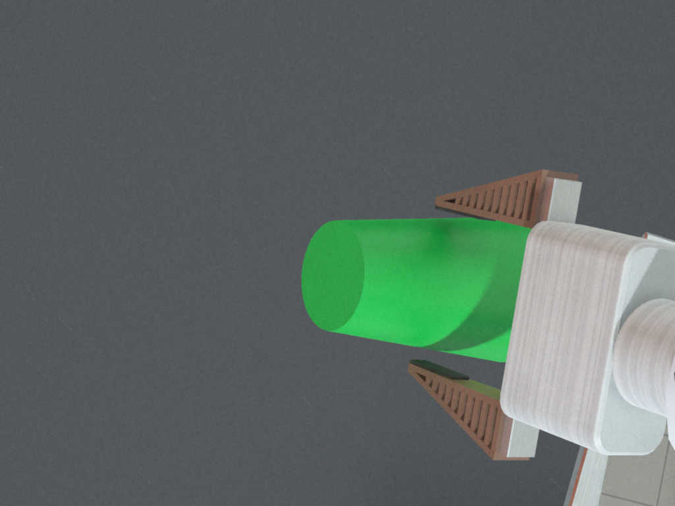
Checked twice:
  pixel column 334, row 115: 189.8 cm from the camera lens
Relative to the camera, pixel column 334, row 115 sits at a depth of 189.8 cm.
